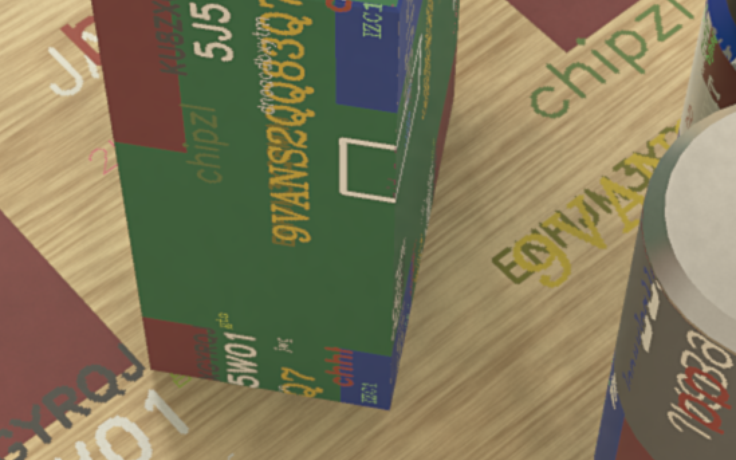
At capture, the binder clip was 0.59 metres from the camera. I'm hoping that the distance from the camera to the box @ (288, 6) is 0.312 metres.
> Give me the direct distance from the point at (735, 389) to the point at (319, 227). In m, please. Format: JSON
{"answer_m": 0.102}
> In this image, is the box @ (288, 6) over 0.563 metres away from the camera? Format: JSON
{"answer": false}
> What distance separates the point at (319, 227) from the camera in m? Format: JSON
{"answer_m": 0.486}
